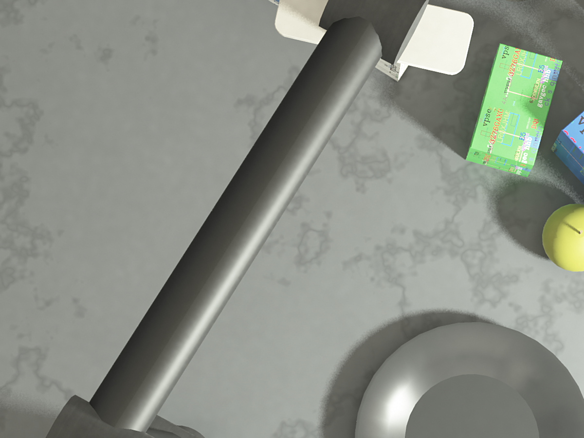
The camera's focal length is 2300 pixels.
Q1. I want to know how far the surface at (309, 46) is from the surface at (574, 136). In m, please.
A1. about 0.28 meters

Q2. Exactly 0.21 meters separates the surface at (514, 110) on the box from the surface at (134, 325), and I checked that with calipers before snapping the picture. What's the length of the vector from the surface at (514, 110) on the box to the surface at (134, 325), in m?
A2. 0.21 meters

